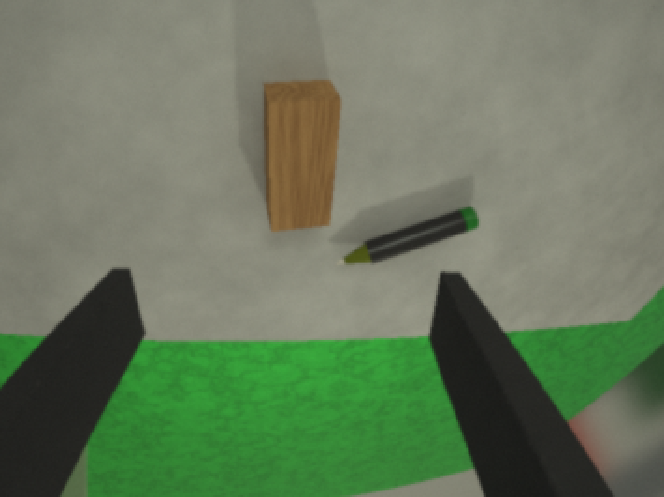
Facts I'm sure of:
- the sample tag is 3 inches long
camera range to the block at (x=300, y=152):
8.6 inches
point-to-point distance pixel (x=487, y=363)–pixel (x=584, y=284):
18.4 inches
